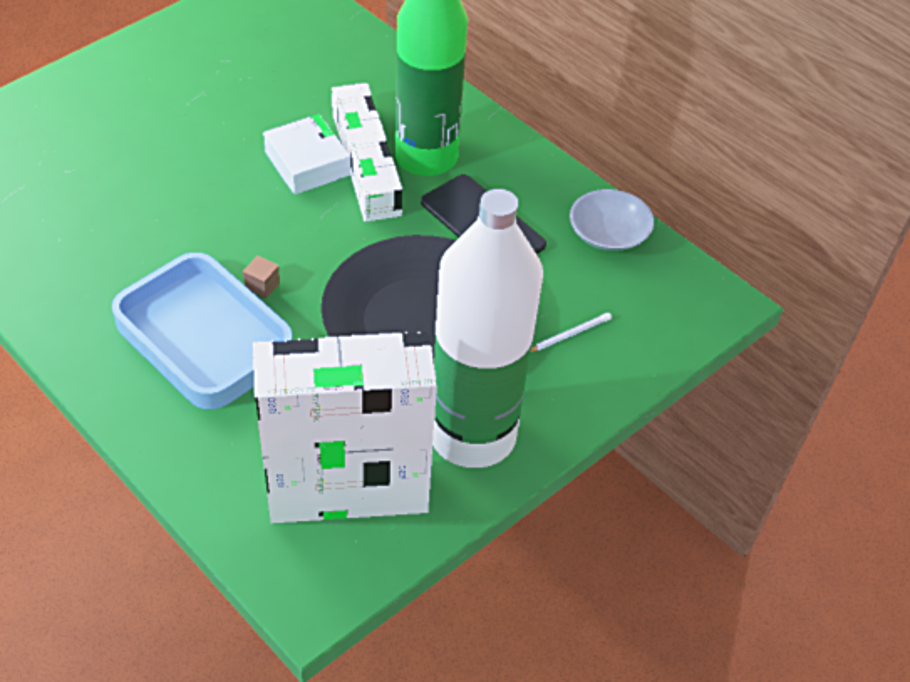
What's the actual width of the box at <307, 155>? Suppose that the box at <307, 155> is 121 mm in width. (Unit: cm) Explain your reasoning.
Real size ~ 12.1 cm (your figure)
There's nothing to calculate: the width is 12.1 cm.
